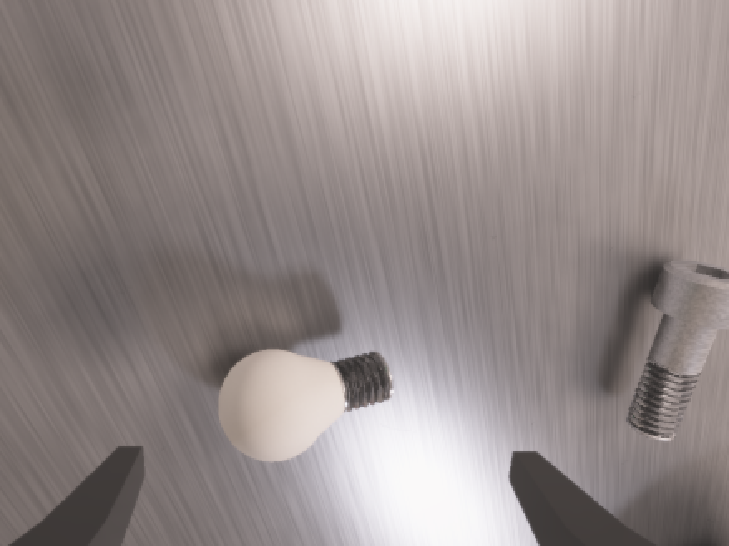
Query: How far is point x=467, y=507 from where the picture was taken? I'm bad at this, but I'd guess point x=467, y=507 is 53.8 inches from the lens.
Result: 10 inches
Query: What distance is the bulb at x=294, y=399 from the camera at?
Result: 6 inches
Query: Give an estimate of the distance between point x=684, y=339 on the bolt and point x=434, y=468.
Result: 4.5 inches
